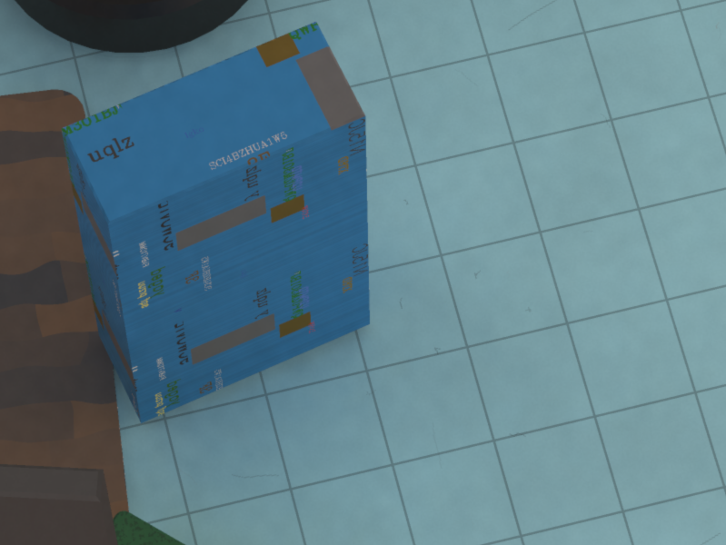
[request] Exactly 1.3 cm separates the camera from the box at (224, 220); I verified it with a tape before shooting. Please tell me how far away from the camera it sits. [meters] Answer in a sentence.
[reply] It looks closer to 1.3 meters, so I'd double-check that 1.3 cm.
